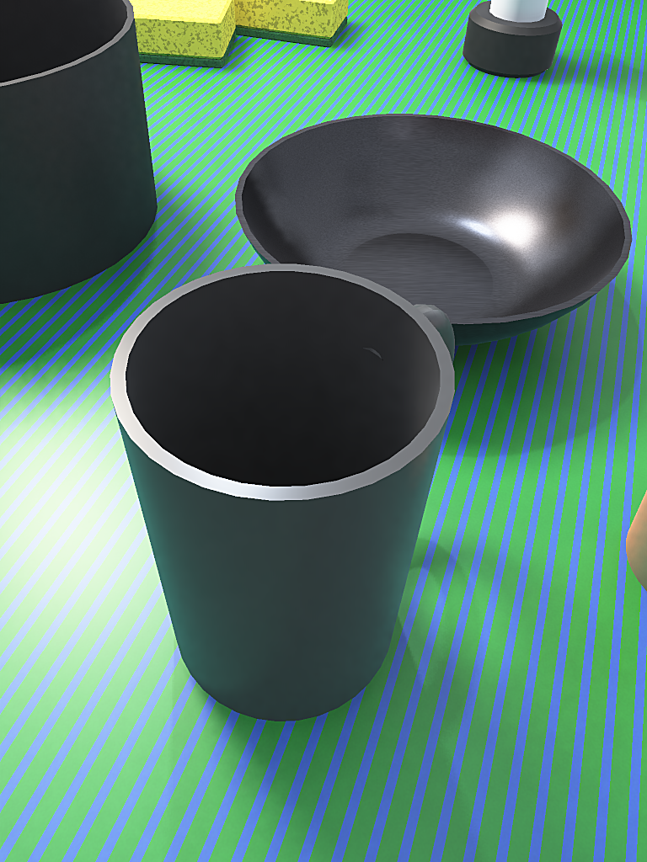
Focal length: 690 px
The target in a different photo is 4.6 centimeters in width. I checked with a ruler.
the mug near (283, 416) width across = 6.6 centimeters
